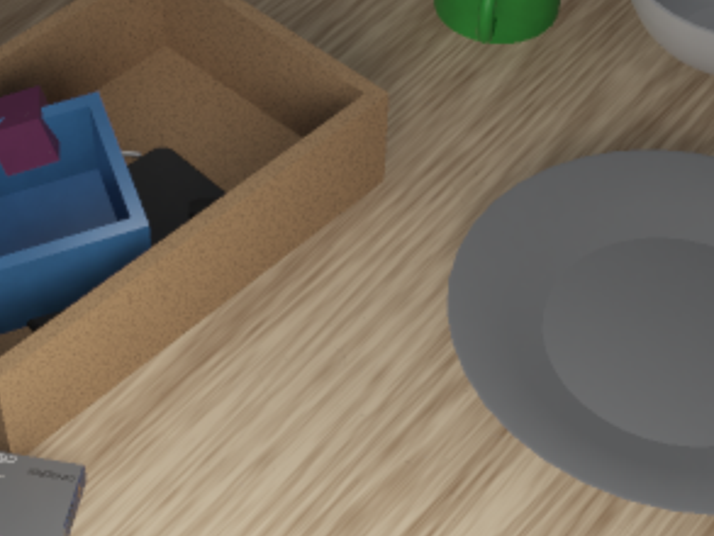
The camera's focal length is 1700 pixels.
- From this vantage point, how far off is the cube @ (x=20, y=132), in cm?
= 96.5
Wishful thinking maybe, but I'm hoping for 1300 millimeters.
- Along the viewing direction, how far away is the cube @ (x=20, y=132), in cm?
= 96.5
